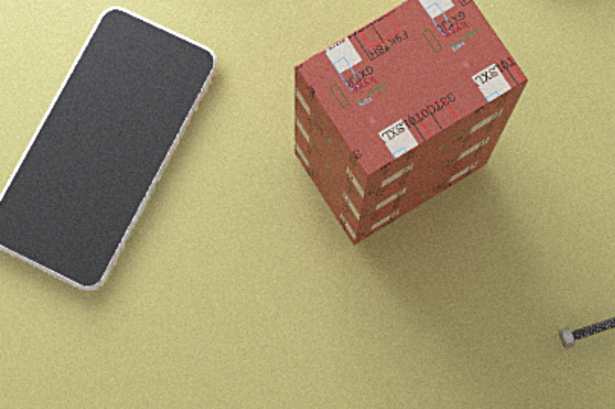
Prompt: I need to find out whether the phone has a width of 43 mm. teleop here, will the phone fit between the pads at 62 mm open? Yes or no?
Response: No.

